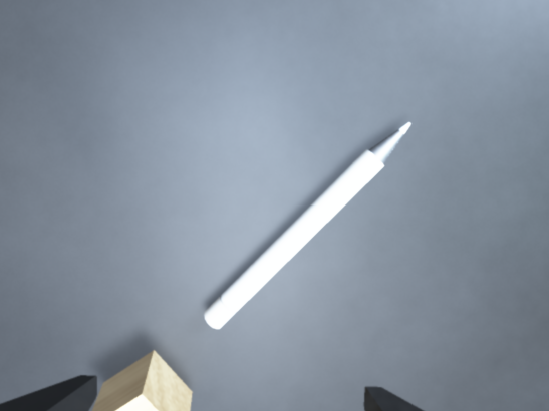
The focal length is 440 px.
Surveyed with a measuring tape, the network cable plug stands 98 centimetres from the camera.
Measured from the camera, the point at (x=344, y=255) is 21.8 centimetres away.
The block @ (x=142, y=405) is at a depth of 19.4 centimetres.
